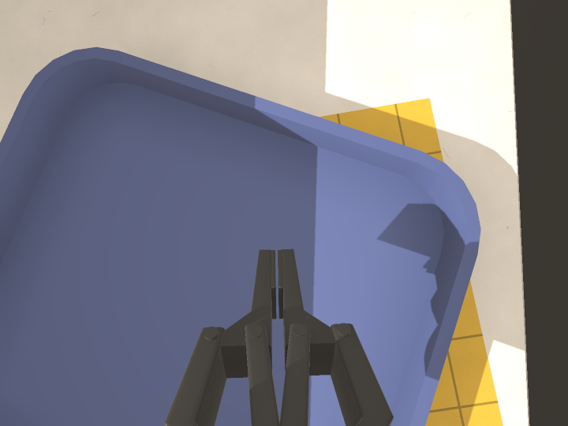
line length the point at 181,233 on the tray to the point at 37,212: 0.098 metres
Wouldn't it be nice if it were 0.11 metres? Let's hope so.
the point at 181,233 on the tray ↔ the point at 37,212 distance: 0.098 metres
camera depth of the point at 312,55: 0.232 metres
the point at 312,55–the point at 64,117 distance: 0.174 metres
